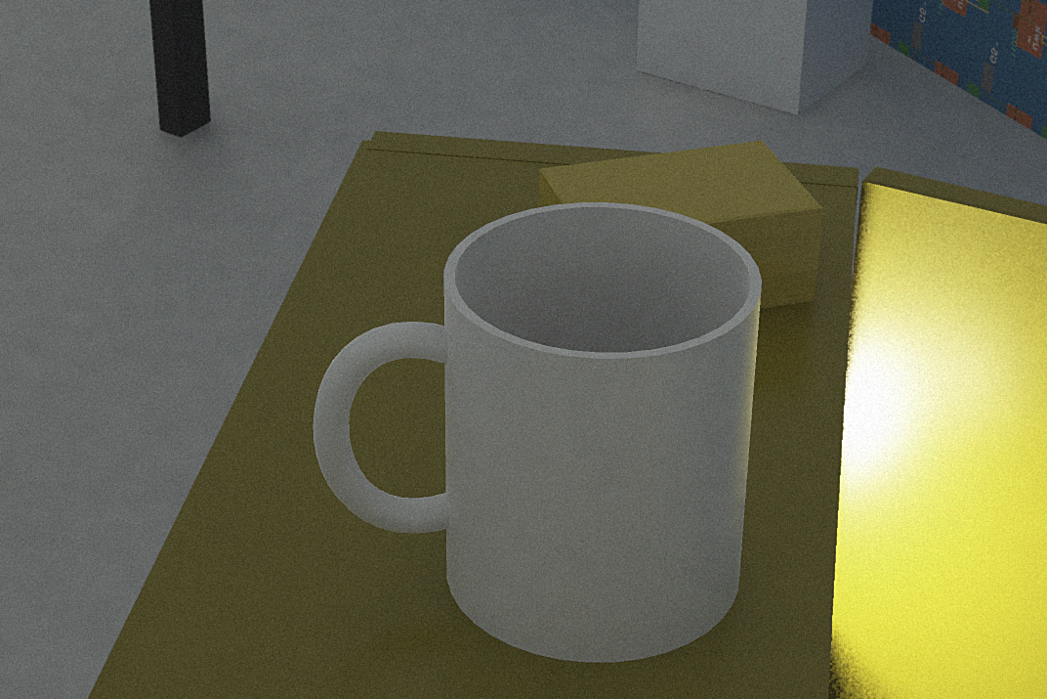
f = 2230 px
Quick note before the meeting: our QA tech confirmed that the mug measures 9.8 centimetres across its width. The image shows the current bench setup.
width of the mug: 9.8 centimetres.
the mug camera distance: 47.8 centimetres.
